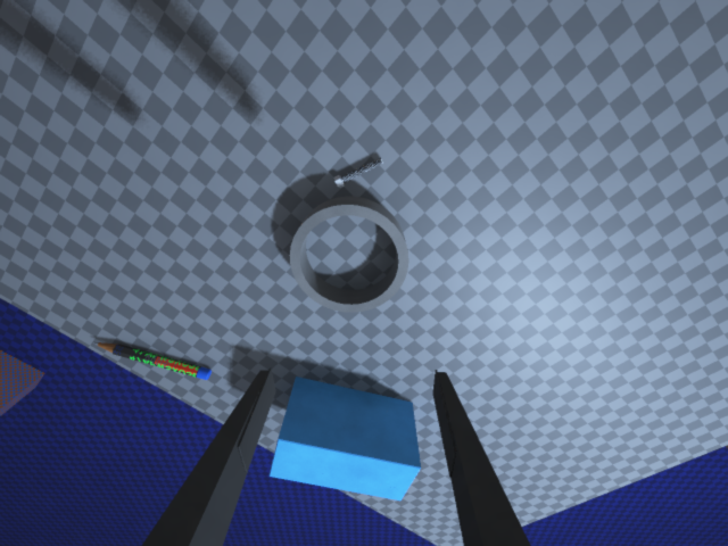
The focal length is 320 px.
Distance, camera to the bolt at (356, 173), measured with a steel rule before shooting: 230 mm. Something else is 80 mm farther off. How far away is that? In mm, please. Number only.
310
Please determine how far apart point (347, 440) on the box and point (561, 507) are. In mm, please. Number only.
365
